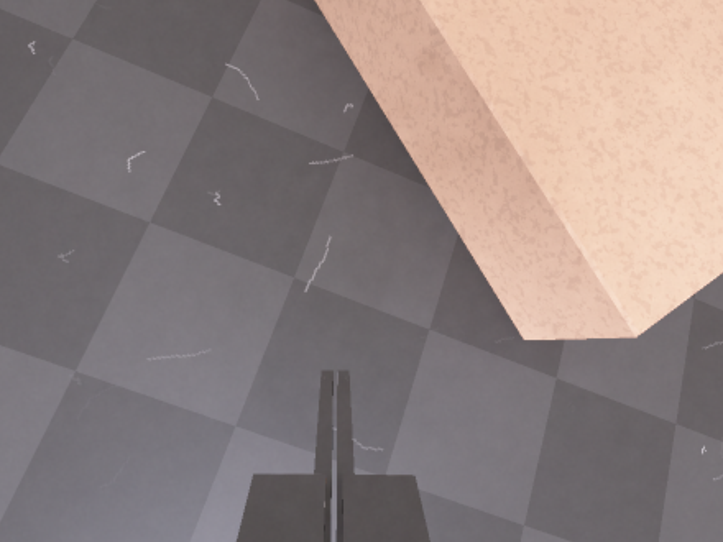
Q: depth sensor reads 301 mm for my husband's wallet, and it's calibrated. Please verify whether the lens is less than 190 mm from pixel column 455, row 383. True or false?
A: True
